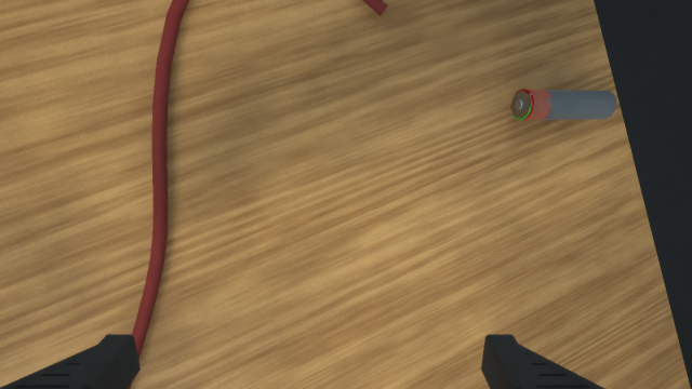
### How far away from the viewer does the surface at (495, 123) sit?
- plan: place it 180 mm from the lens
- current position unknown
Its depth is about 188 mm.

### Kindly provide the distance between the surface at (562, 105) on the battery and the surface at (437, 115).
Close to 59 mm.

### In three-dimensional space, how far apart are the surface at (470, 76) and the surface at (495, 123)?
The distance is about 26 mm.

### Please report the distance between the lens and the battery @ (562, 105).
The depth is 180 mm.

